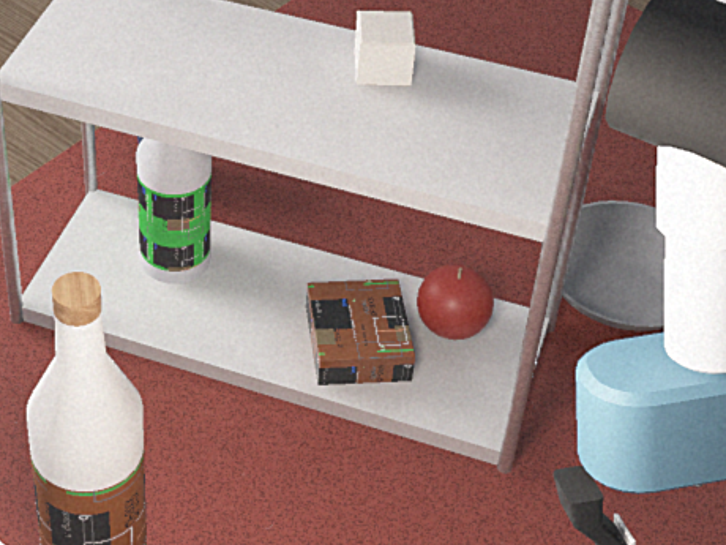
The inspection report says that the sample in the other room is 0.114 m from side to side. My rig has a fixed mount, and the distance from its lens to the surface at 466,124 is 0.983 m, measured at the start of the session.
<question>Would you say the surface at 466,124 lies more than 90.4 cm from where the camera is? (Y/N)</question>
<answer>Y.</answer>
